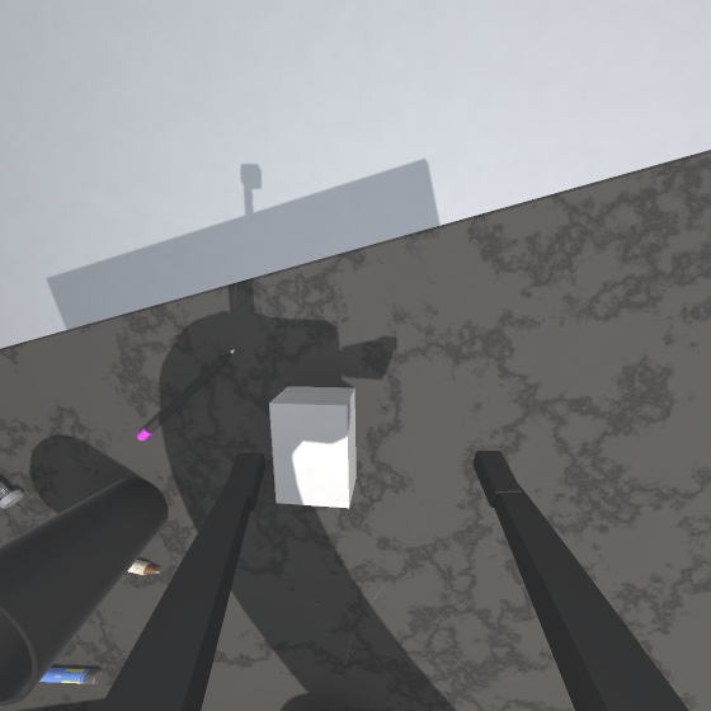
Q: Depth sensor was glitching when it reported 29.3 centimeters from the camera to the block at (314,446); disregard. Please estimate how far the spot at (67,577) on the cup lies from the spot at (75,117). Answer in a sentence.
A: Taking depth into account, the spot at (67,577) on the cup and the spot at (75,117) are 138.4 centimeters apart.
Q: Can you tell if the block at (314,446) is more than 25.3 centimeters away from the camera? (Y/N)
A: N
